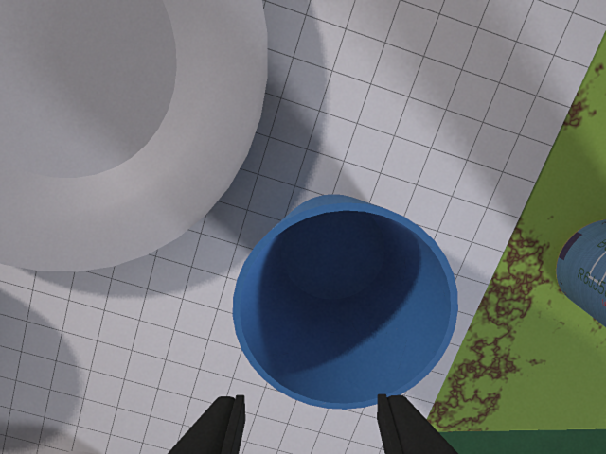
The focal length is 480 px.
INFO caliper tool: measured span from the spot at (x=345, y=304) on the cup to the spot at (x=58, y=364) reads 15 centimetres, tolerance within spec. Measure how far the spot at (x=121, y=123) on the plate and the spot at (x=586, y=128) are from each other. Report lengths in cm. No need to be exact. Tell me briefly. It comes to 21 centimetres.
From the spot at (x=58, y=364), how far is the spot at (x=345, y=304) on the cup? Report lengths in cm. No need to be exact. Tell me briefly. The answer is 15 centimetres.
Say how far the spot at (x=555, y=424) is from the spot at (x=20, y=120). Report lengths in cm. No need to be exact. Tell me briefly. It comes to 30 centimetres.
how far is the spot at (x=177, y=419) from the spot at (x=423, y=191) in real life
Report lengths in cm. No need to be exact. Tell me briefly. It comes to 17 centimetres.
